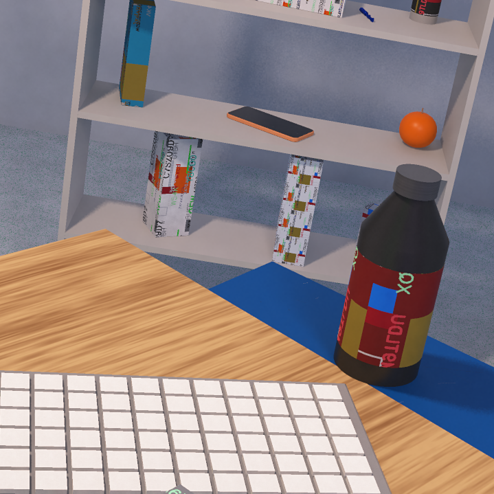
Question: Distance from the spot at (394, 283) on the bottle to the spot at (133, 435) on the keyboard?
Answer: 19.9 cm

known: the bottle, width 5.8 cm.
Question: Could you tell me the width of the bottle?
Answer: 5.8 cm

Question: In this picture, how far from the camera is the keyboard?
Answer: 68.7 cm

